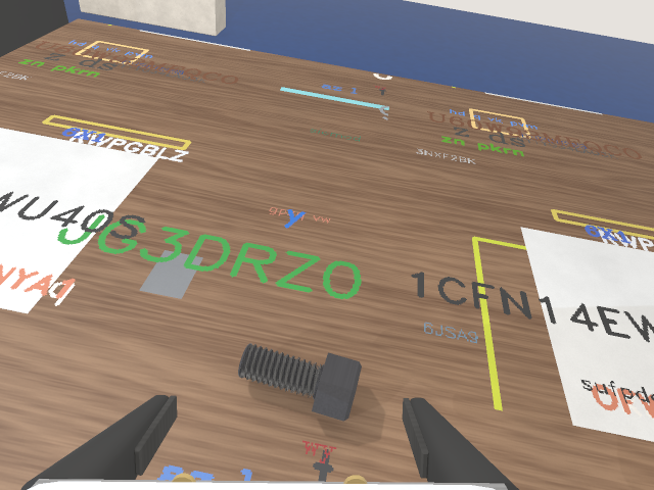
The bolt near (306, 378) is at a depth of 7.9 inches.
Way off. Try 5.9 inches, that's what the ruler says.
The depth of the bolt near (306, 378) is 5.9 inches.
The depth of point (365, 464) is 5.7 inches.
